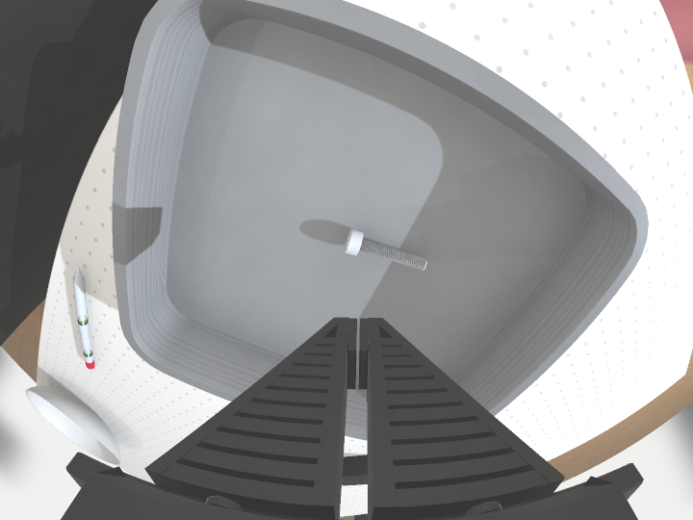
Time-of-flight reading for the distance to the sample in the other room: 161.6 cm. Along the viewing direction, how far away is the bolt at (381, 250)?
14.5 cm
